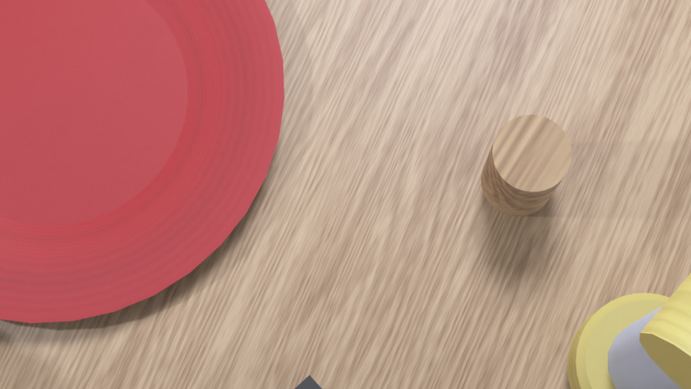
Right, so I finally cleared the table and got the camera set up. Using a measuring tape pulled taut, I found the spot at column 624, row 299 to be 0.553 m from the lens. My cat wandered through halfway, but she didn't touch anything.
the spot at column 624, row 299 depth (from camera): 0.553 m
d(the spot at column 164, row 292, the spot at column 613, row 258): 0.194 m
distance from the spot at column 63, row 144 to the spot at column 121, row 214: 0.041 m
